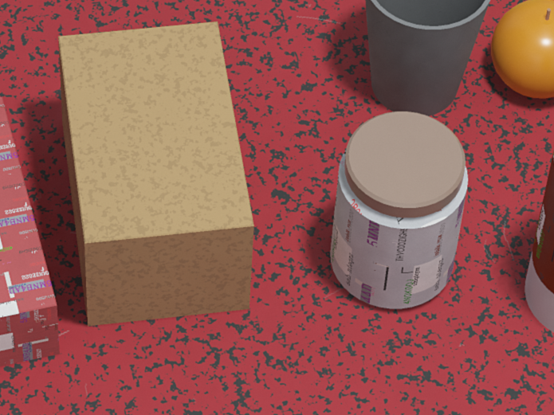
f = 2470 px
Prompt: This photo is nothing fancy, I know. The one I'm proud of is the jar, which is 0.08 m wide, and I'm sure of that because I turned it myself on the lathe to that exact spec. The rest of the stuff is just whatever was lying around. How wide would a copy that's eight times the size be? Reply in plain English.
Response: Going by the figure you gave, it's 0.64 m.

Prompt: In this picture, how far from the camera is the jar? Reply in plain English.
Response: The depth of the jar is 1.53 m.

